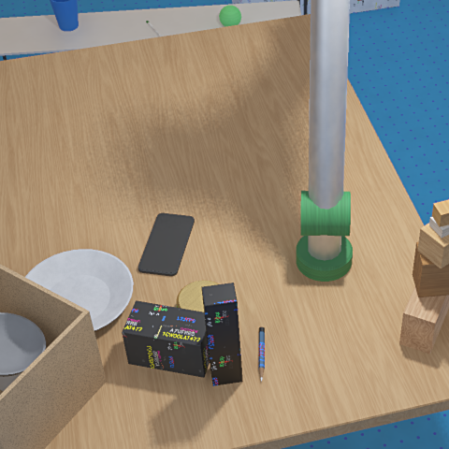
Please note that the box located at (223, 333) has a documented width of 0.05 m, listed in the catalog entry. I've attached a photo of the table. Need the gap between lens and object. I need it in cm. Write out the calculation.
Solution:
Actual size = 5.0 cm (as stated)
Edge pixels: (206, 336), (239, 332)
Size in the image = √((239 - 206)² + (336 - 332)²) = 33 px
Focal length ≈ 930 px
Depth = focal length · actual size / size in the image = 930 · 5.0 / 33 = 140.9 cm
